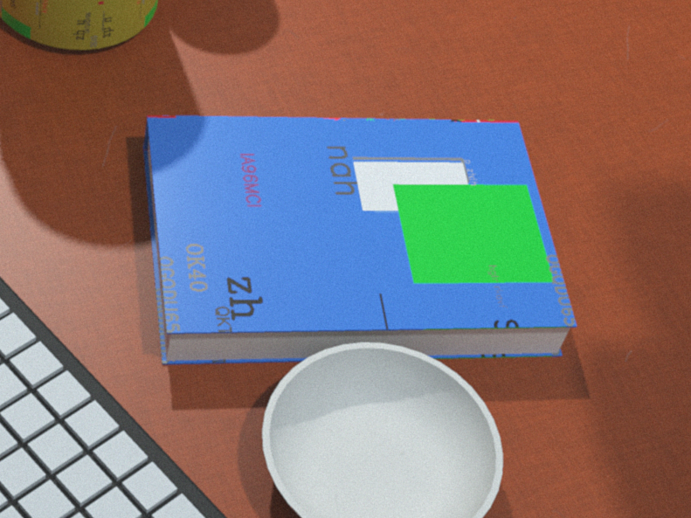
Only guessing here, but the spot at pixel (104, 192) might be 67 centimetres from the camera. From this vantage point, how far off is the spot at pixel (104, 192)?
Close to 75 centimetres.
